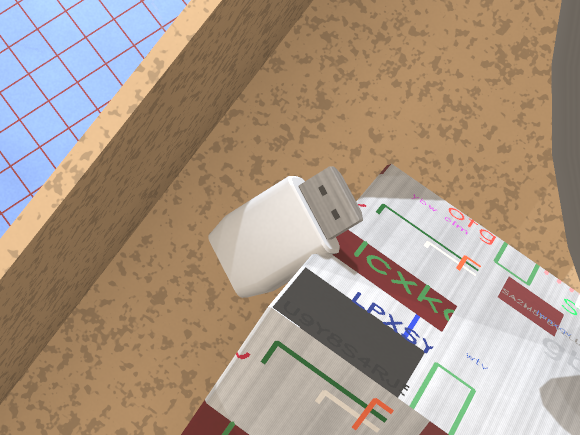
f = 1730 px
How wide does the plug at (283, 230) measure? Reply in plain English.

1.8 centimetres wide.

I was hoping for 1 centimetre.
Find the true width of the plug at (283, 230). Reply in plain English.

About 1.8 centimetres.

